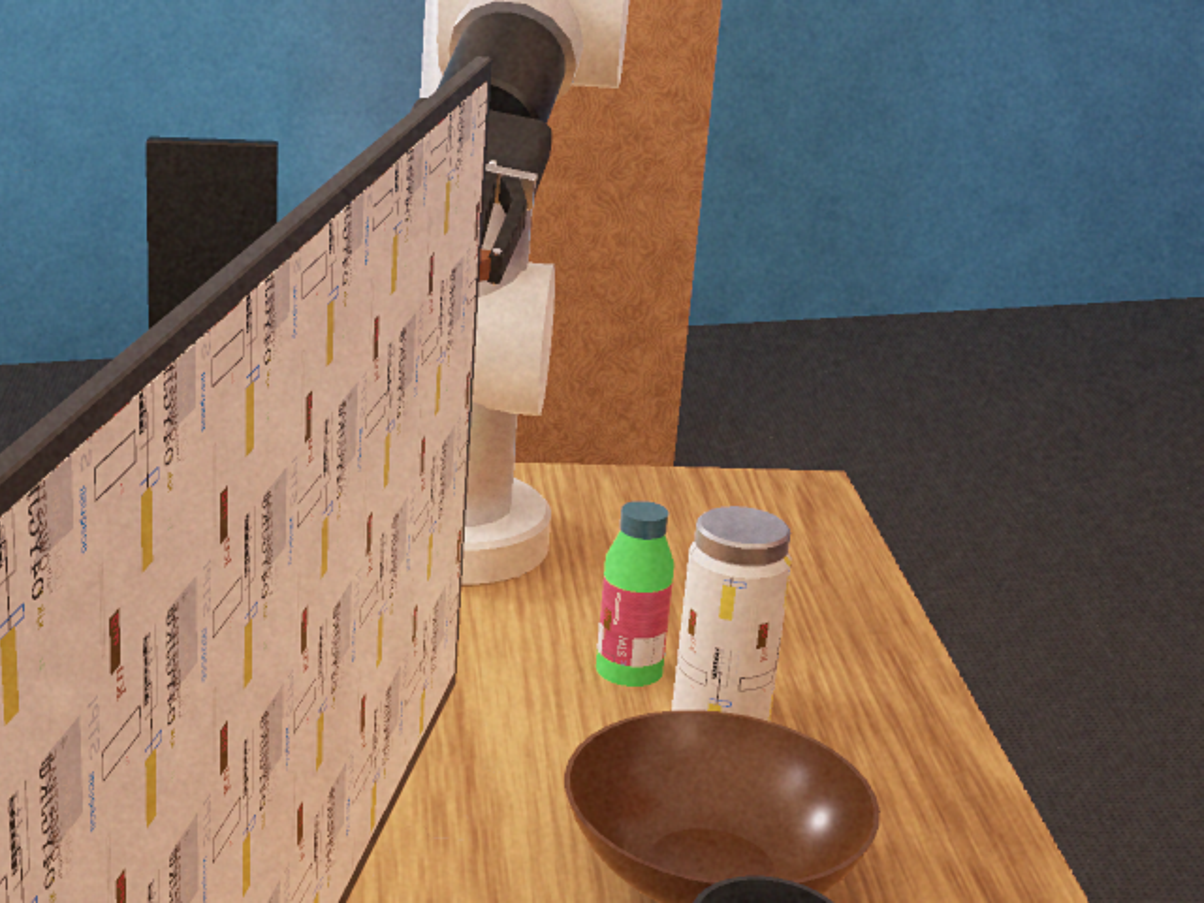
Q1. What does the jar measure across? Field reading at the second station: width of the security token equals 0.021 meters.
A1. 0.059 meters or so.

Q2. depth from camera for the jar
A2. About 1.128 meters.

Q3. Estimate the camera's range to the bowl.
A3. It's about 1.109 meters away.

